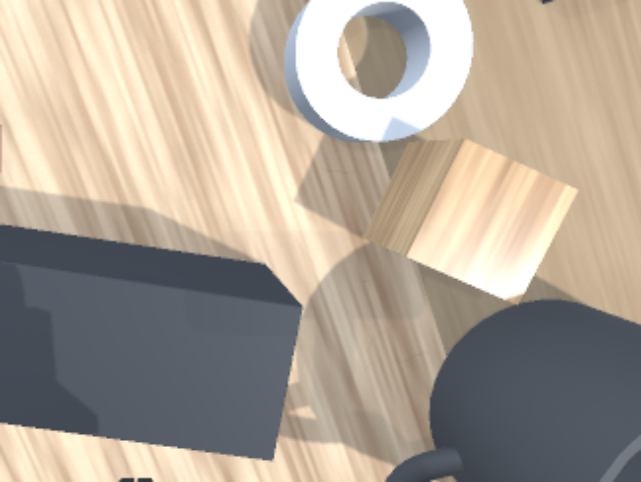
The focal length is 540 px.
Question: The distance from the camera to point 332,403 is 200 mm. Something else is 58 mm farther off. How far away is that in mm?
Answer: 258 mm.

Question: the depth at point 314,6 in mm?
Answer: Roughly 161 mm.

